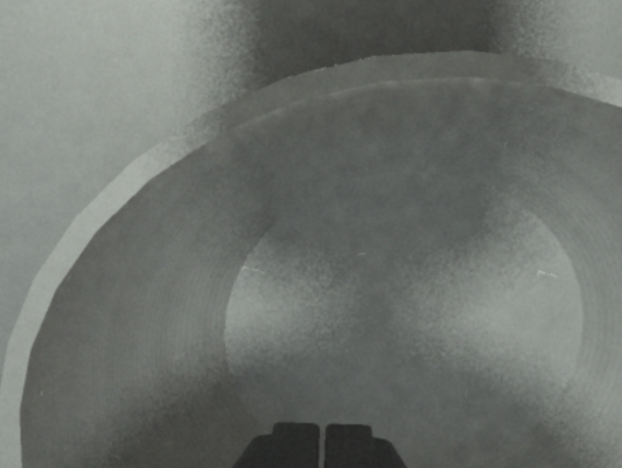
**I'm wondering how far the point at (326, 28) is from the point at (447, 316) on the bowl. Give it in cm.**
5.5 centimeters.

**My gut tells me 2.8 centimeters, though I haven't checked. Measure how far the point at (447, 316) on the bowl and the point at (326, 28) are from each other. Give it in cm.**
5.5 centimeters.

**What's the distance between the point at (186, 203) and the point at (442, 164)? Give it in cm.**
4.2 centimeters.

